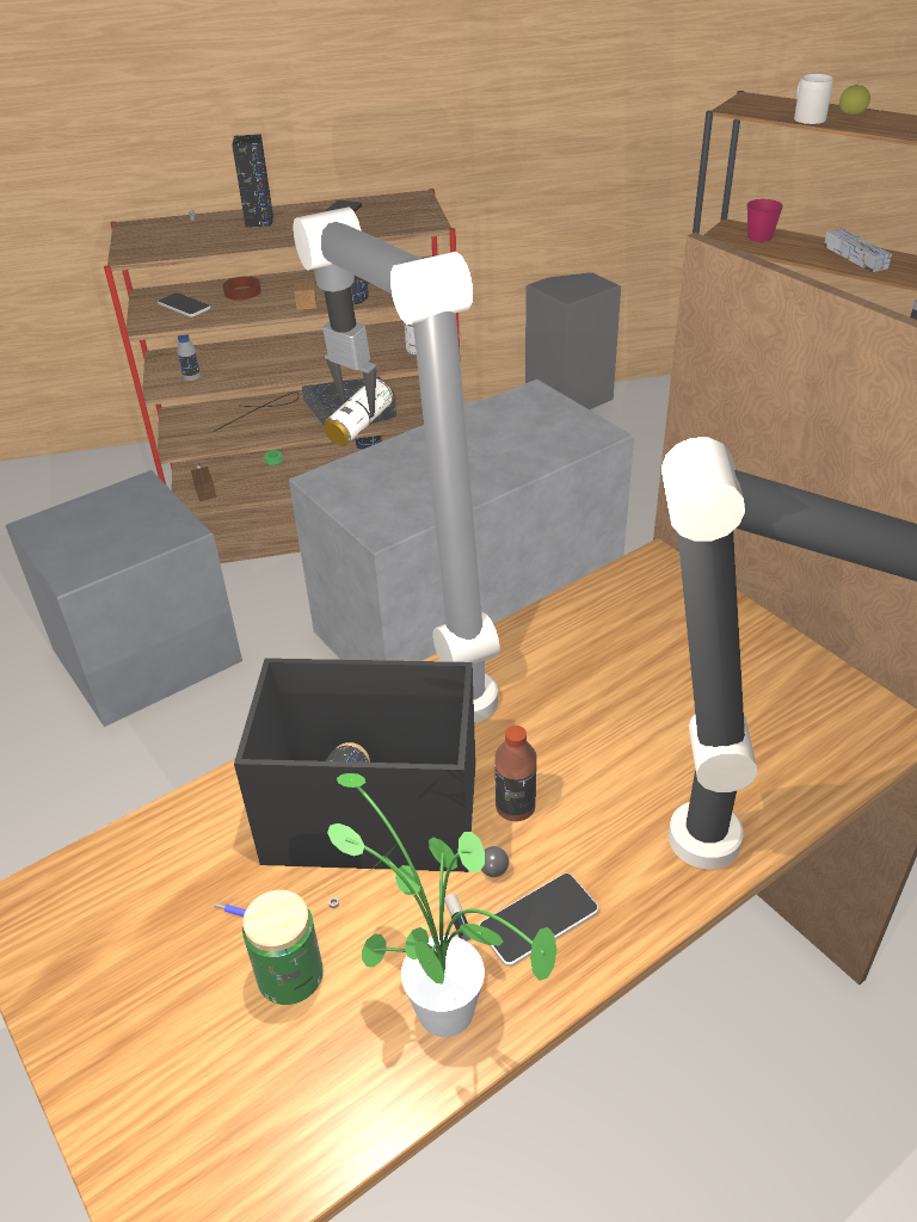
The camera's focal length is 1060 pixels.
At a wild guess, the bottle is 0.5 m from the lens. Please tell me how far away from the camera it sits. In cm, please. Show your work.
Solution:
Physical size ≈ 5.6 cm
Edge pixels: (496, 773), (535, 773)
Size in the image = 535 - 496 = 39 px
Distance = focal length × physical size / size in the image = 1060 × 5.6 / 39 = 152.2 cm
